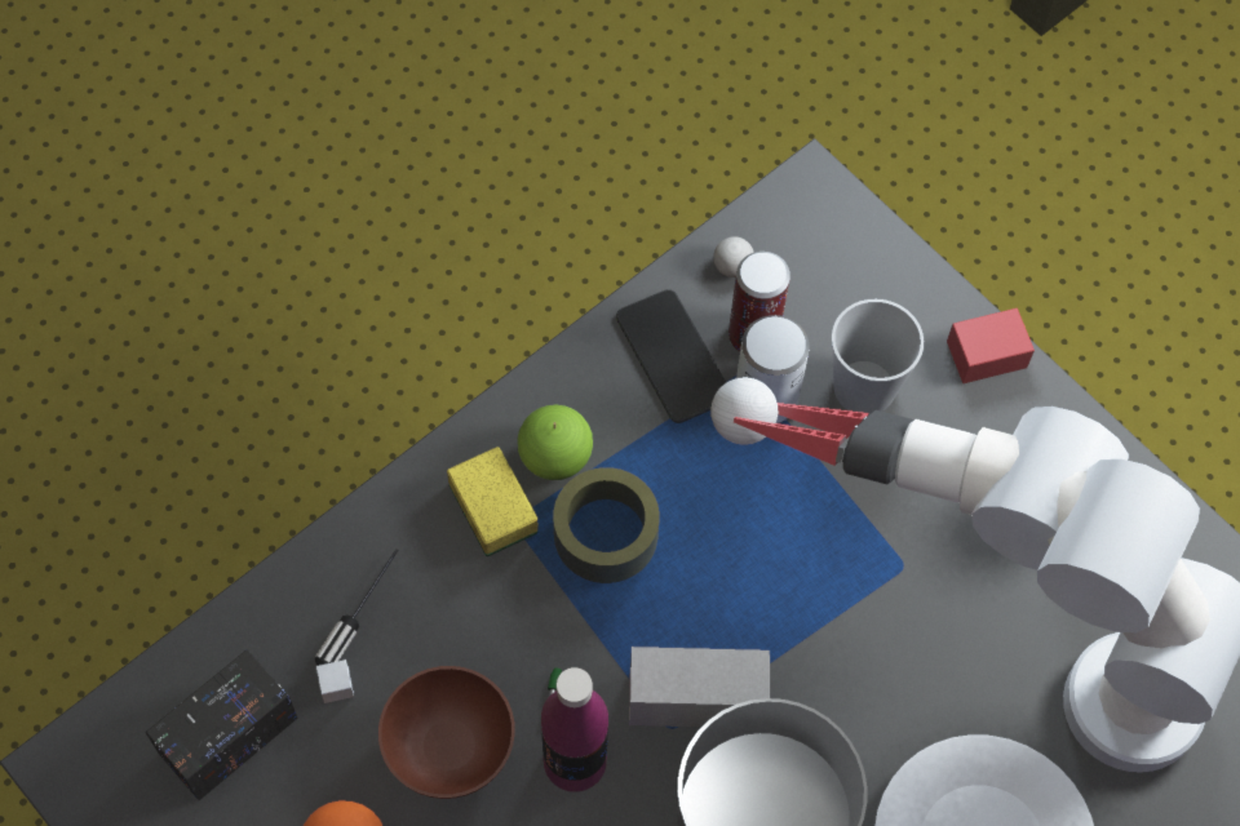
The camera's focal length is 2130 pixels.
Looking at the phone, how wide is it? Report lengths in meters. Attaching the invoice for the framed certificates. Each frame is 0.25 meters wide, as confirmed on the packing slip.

I'd say 0.07 meters.

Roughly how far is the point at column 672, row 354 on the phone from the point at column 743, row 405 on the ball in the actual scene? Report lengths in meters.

~0.29 meters

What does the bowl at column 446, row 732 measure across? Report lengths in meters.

It measures about 0.12 meters.

